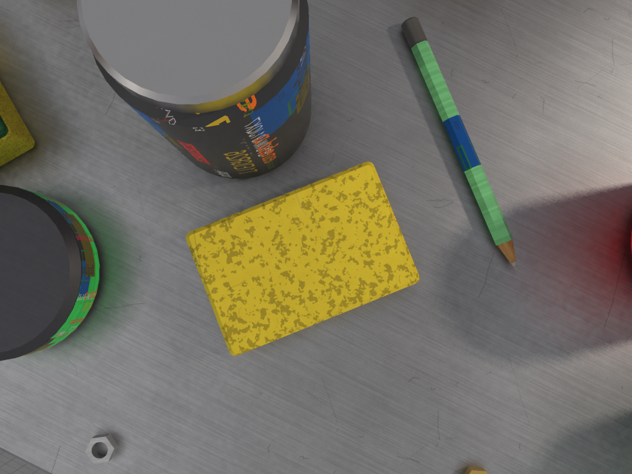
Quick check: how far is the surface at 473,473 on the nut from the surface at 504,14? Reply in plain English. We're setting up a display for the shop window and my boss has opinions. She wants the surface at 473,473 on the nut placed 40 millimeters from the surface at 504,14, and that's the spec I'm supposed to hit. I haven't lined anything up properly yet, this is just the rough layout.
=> Roughly 245 millimeters.
